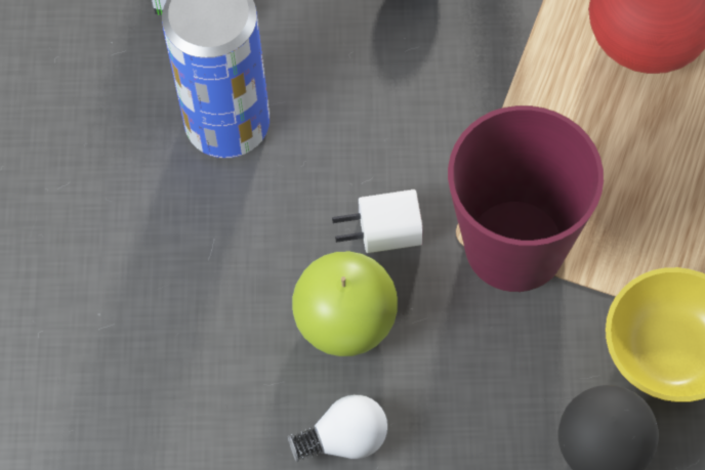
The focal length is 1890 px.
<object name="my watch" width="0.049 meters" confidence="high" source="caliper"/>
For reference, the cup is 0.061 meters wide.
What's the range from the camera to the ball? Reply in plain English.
0.746 meters from the camera.
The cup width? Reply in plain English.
0.061 meters wide.
